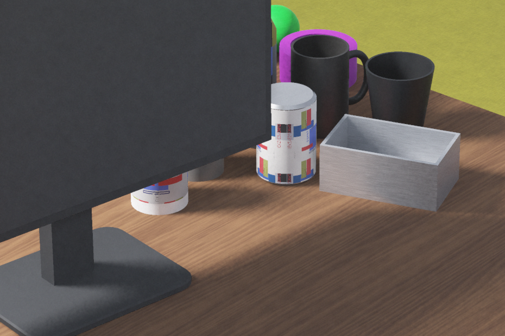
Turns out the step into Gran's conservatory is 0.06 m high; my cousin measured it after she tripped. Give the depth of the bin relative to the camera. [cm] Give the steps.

Real span ≈ 17.5 cm
Edges: (320, 150), (458, 174)
Span in the image = sqrt((458 - 320)^2 + (174 - 150)^2) = 140 px
Focal length ≈ 2290 px
Distance = focal length * real span / span in the image = 2290 * 17.5 / 140 = 286.2 cm
